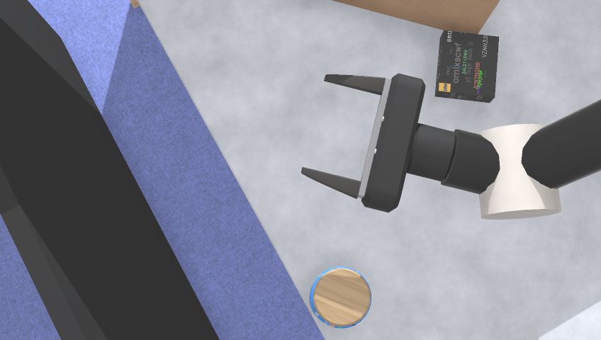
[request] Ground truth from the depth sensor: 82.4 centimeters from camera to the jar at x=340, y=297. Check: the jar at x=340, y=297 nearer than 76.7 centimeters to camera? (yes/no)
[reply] no
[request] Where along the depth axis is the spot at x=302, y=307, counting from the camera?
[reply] 175.3 centimeters
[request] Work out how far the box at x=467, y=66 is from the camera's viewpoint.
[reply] 98.4 centimeters
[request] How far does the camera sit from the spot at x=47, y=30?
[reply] 171.8 centimeters
